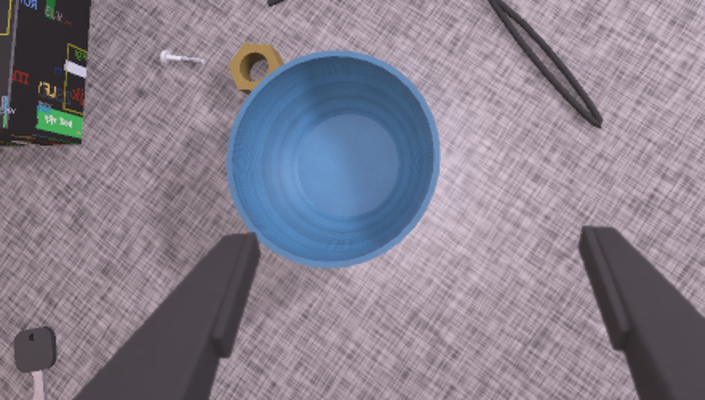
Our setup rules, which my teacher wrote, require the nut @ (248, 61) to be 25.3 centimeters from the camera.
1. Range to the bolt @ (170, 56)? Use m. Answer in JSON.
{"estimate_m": 0.324}
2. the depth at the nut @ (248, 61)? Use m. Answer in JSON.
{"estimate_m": 0.311}
